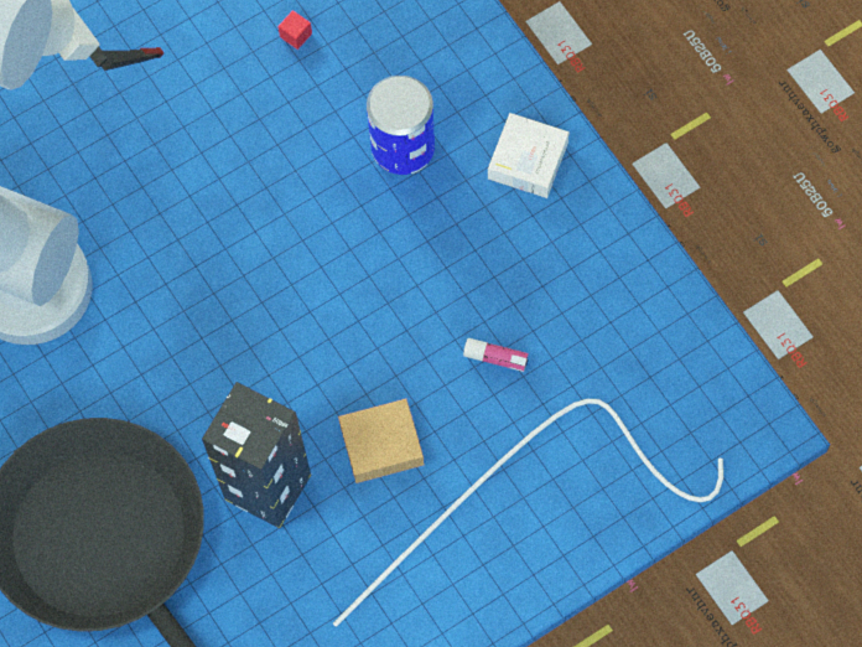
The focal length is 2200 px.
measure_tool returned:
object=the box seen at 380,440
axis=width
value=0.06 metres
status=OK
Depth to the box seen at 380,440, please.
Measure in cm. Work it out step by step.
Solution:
Real size = 6.0 cm (given)
Edge pixels: (347, 449), (416, 431)
Apparent size = sqrt((416 - 347)^2 + (449 - 431)^2) = 71 px
Distance from the camera = focal length * real size / apparent size = 2200 * 6.0 / 71 = 185.9 cm
